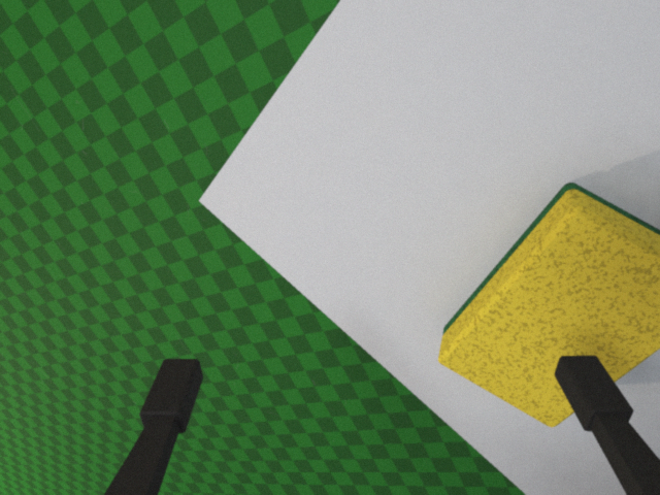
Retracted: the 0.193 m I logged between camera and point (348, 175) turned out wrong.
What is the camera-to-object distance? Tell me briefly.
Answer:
The range from the camera to point (348, 175) is 0.205 m.
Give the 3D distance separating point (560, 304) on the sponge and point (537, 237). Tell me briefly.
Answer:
Straight-line distance, point (560, 304) on the sponge to point (537, 237): 0.027 m.
